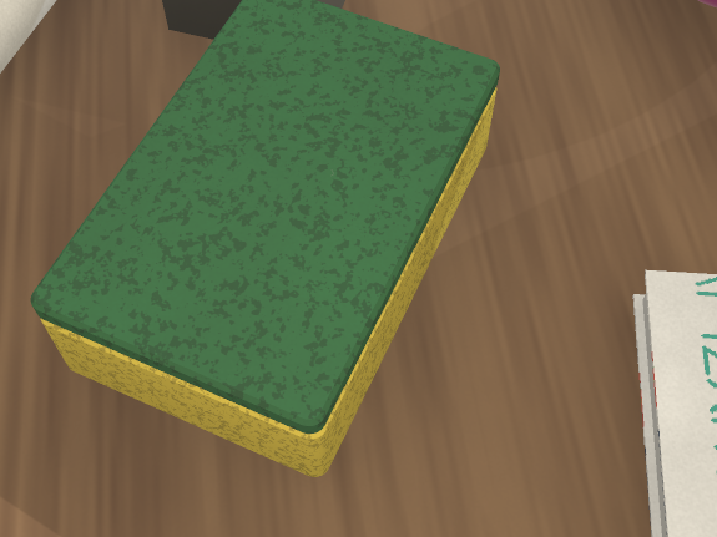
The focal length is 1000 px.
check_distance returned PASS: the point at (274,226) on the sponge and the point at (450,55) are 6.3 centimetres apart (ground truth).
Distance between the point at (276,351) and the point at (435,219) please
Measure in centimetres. 5.4
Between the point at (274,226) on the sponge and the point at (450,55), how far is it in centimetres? 6.3
